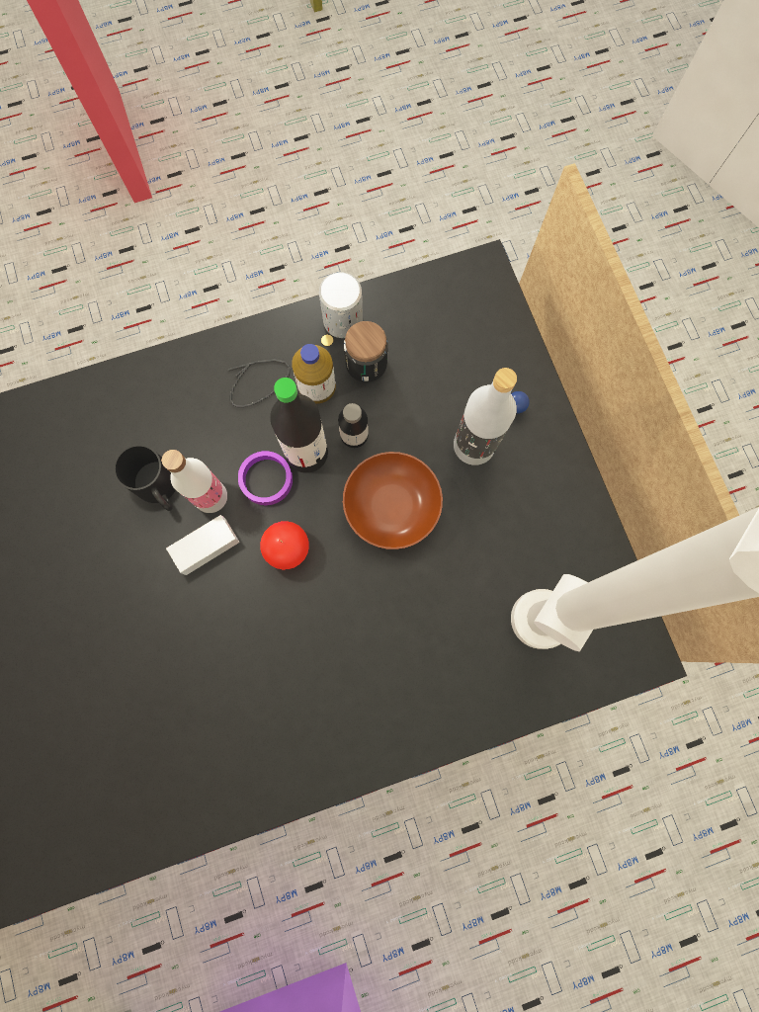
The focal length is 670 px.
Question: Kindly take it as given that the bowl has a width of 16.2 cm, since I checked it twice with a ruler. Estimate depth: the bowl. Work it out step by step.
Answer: Actual span ≈ 16.2 cm, as given
Opposite edges: (343, 500), (442, 500)
Span in the image = 442 - 343 = 99 px
Depth = focal length · actual span / span in the image = 670 · 16.2 / 99 = 109.6 cm
